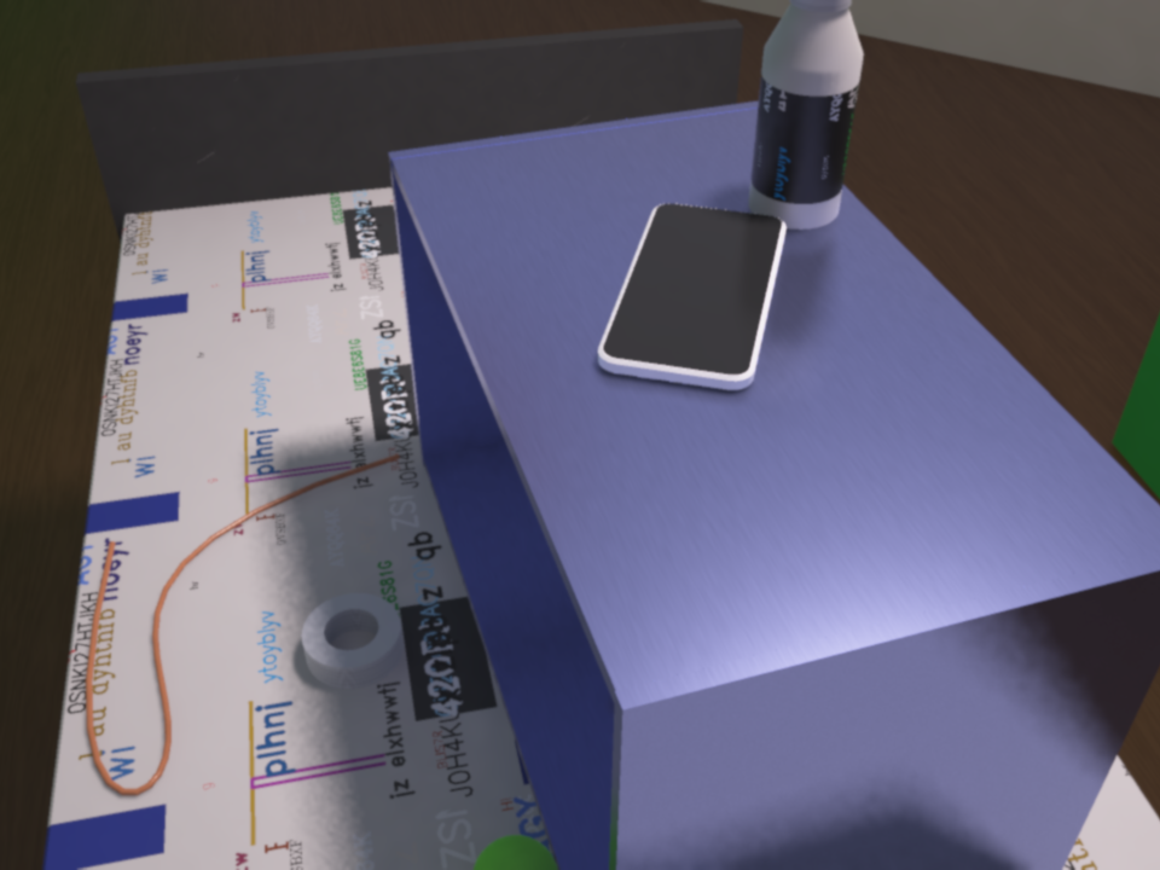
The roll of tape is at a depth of 28 inches.
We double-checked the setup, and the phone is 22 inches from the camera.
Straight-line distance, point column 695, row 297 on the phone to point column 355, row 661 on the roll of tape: 11 inches.
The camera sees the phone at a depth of 22 inches.
